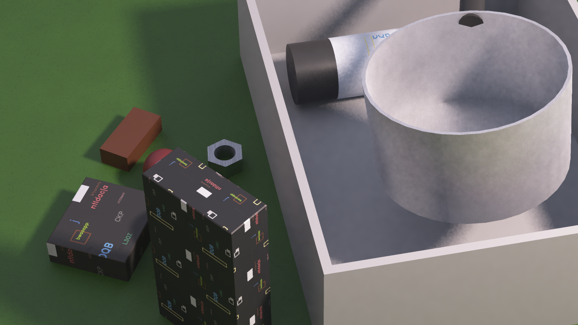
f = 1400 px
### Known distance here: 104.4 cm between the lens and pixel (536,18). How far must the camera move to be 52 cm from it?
52.4 cm.

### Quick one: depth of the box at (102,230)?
~92 cm.

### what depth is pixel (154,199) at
~81 cm.

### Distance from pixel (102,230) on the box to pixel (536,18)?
~36.5 cm.

